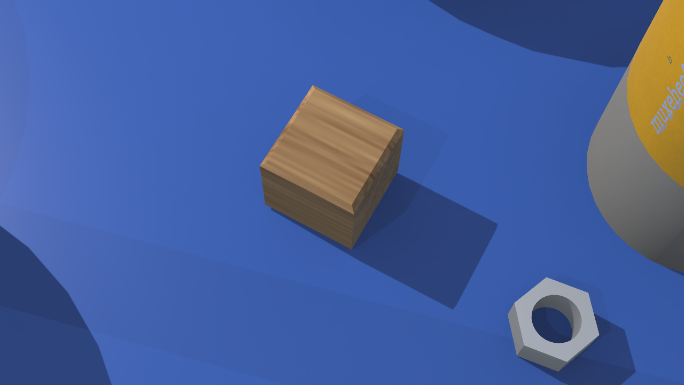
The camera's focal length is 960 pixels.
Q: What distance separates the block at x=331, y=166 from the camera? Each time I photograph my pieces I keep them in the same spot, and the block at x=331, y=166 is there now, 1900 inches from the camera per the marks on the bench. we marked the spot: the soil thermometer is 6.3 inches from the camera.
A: About 9.4 inches, going by the photo. Is 1900 inches a typo?
